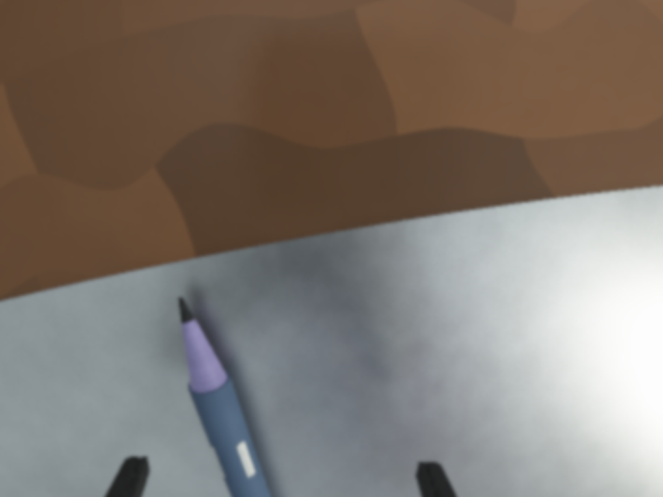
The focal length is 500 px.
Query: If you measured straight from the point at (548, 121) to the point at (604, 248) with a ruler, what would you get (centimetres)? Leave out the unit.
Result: 4.2
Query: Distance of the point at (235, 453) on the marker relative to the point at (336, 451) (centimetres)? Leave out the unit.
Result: 3.5
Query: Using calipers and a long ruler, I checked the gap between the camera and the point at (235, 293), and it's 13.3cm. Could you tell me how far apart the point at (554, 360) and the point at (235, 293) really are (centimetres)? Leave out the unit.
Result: 10.2
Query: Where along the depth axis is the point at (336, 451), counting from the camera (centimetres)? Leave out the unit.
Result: 15.3
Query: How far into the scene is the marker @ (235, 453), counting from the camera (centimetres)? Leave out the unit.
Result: 13.6
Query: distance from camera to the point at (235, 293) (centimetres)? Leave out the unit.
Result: 13.3
